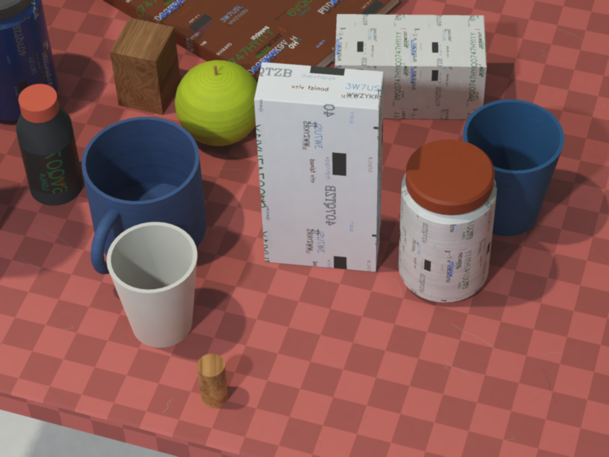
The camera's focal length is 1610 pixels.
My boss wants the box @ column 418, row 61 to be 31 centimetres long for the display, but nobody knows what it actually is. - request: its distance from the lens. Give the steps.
Actual size ~ 12.5 cm
Edge pixels: (335, 66), (486, 67)
Apparent size = sqrt((486 - 335)**2 + (67 - 66)**2) = 151 px
Depth = focal length * actual size / apparent size = 1610 * 12.5 / 151 = 133.3 cm
